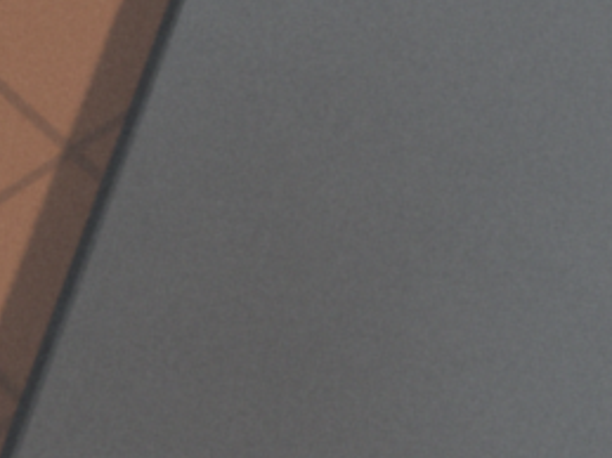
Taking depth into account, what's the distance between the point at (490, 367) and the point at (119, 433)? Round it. approximately 3 cm
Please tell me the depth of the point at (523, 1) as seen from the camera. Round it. approximately 28 cm
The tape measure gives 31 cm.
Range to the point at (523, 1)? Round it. 31 cm
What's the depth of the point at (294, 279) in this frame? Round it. approximately 29 cm
